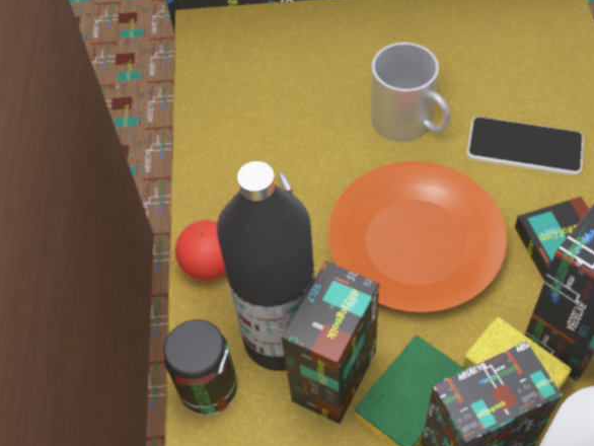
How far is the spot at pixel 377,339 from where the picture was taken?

969 mm

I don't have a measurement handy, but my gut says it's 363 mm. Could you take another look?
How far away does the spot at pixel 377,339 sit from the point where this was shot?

969 mm

